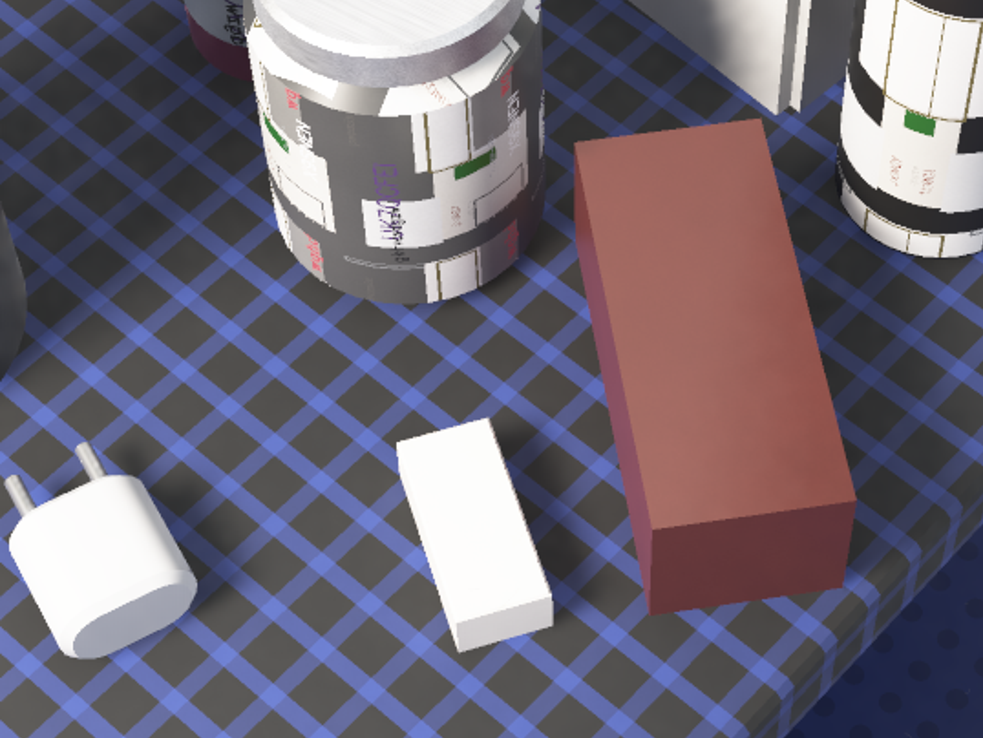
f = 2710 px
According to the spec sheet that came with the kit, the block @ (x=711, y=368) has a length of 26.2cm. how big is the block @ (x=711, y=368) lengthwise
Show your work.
Physical size = 26.2 cm (as stated)
There's nothing to calculate: the length is 26.2 cm.
